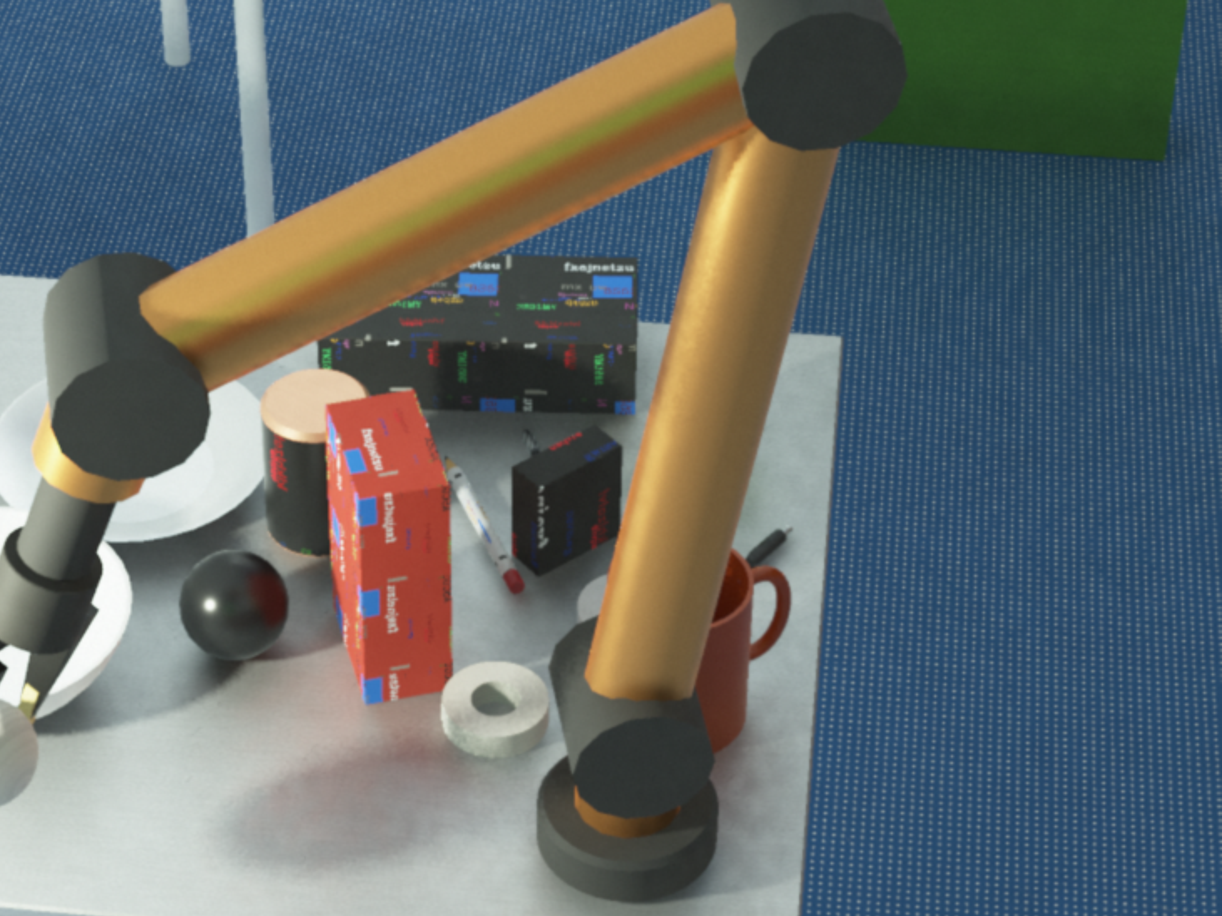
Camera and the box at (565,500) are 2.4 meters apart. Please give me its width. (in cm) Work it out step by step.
Distance ~ 240.0 cm, as given
Edge pixels: (512, 528), (621, 473)
Size in pixels = sqrt((621 - 512)**2 + (528 - 473)**2) = 122 px
Focal length ~ 3570 px
Physical size = distance * size in pixels / focal length = 240.0 * 122 / 3570 = 8.2 cm
